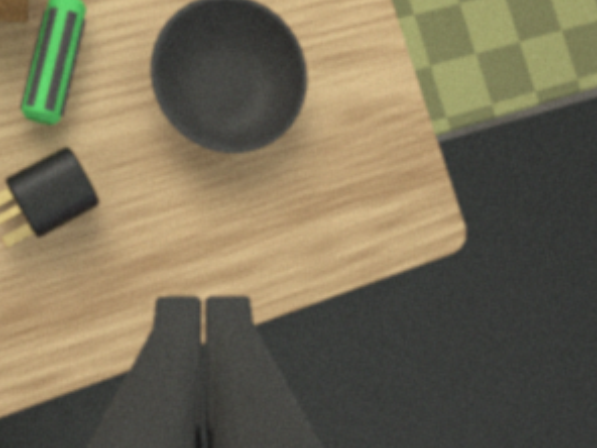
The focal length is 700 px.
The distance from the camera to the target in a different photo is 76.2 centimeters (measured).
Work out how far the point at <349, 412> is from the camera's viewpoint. 124.9 centimeters.
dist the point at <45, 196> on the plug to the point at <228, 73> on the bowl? 13.6 centimeters.
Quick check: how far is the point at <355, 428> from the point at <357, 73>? 91.4 centimeters.
